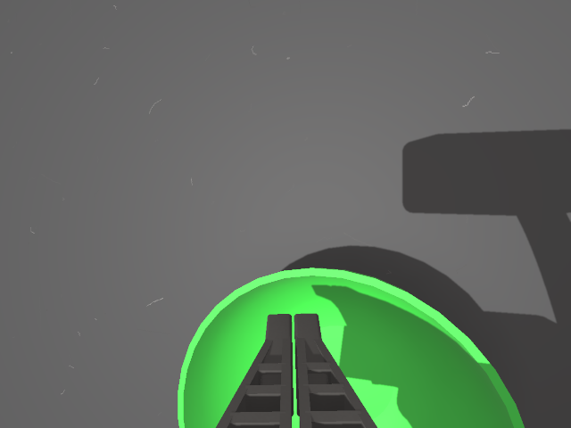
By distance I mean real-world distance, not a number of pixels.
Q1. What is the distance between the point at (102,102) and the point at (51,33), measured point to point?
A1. Approximately 7.8 cm

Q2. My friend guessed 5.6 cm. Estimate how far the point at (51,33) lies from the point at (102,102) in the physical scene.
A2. Approximately 7.8 cm

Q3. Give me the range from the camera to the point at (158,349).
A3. Approximately 21.1 cm

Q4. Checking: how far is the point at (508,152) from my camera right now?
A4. Approximately 14.4 cm

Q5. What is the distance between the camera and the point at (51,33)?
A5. Approximately 23.6 cm

